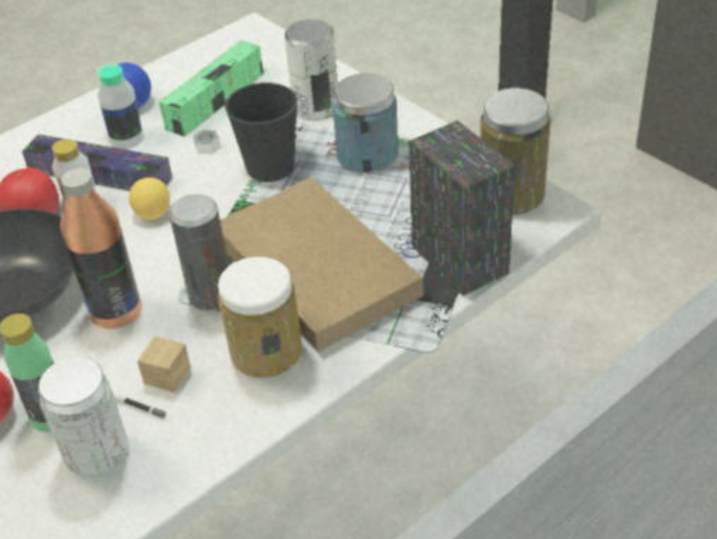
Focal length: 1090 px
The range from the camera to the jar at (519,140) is 124cm.
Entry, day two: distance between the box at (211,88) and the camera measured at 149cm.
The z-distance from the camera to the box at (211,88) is 149cm.
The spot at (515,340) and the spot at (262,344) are 120cm apart.
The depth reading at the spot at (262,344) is 111cm.
